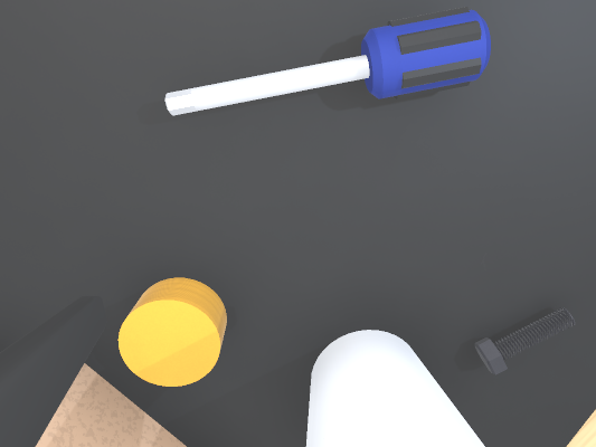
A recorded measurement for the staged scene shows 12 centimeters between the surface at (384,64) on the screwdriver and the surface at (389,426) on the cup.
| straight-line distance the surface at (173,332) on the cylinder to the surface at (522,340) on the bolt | 15.9 centimeters |
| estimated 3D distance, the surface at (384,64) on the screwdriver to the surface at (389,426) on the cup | 12 centimeters |
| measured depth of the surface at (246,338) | 20.2 centimeters |
